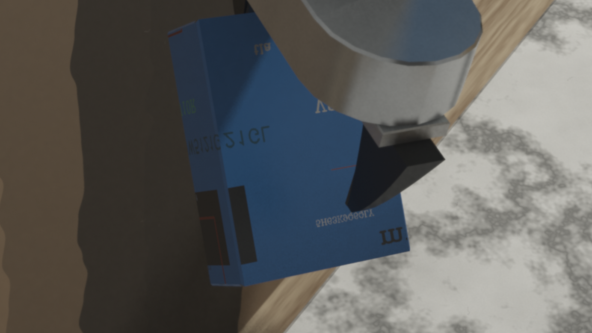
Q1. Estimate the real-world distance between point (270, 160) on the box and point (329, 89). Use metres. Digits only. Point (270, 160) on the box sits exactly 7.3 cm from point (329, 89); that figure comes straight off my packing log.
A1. 0.073

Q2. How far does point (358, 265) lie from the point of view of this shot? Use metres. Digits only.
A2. 0.806

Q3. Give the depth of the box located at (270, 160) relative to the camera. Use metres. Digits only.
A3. 0.508

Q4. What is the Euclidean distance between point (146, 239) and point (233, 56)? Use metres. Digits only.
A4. 1.027

